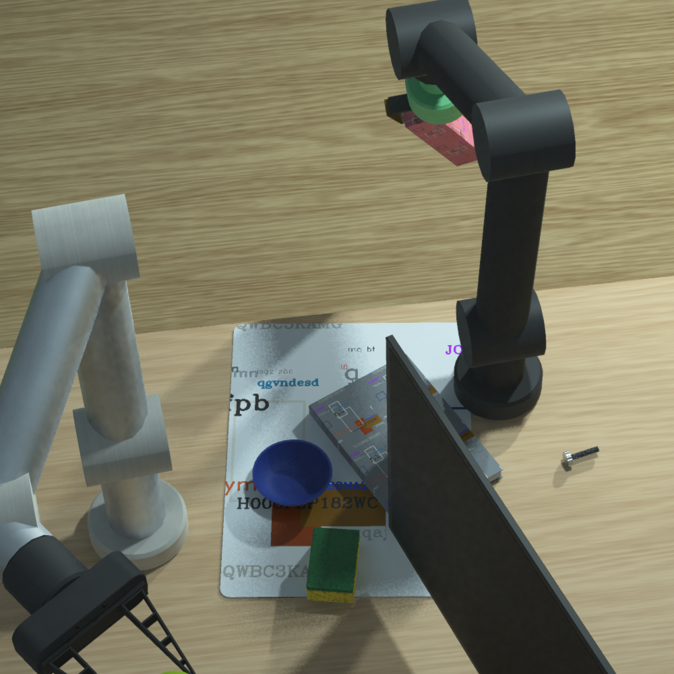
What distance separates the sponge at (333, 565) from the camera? 2.56m
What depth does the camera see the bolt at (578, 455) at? 2.67m
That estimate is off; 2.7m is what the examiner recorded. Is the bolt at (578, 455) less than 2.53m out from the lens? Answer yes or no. no
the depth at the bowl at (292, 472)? 2.7m
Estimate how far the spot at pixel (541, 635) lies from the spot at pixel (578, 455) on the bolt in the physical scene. 0.59m
